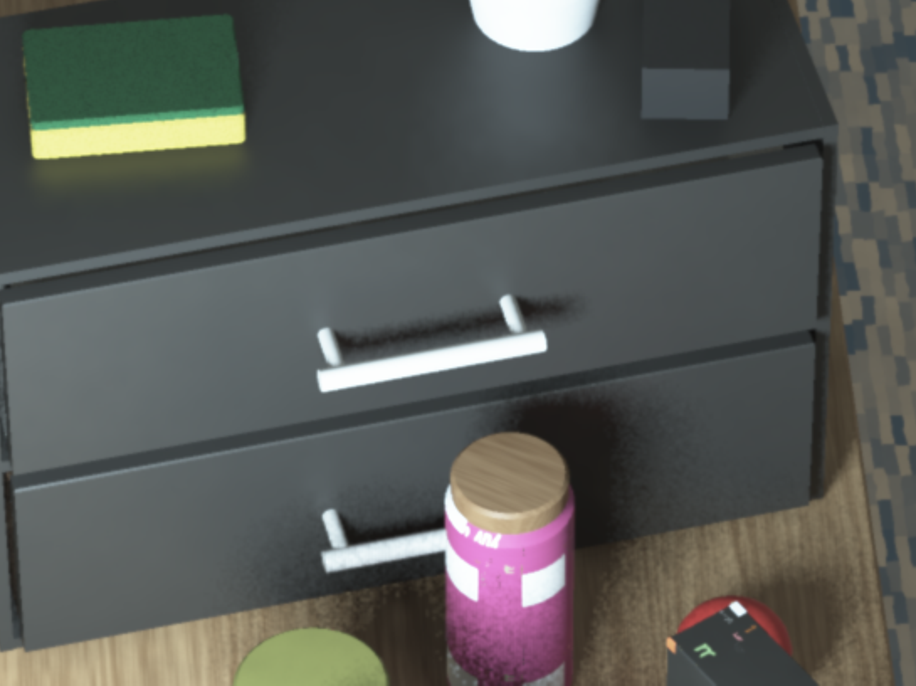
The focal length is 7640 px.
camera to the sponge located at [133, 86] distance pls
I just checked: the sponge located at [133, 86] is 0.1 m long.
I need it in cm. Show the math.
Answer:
Physical size = 10.0 cm (your figure)
Edge pixels: (28, 94), (239, 78)
Size in pixels = √((239 - 28)² + (94 - 78)²) = 212 px
Distance from the camera = focal length × physical size / size in pixels = 7640 × 10.0 / 212 = 360.4 cm
